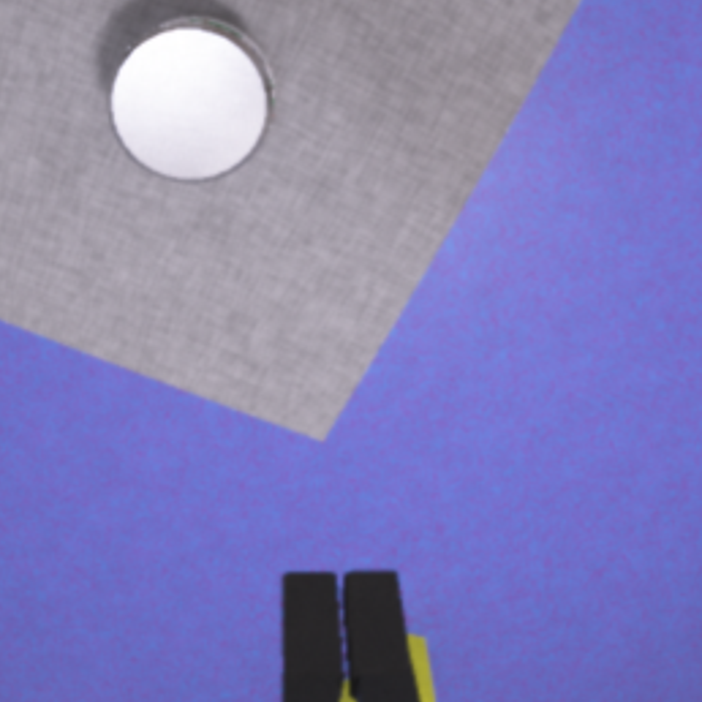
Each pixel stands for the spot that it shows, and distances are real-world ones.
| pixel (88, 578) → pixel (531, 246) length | 126.8 cm. |
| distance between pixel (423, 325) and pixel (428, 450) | 30 cm. |
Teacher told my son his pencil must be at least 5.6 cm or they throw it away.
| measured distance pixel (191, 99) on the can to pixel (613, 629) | 202.9 cm. |
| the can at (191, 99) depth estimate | 35.2 cm. |
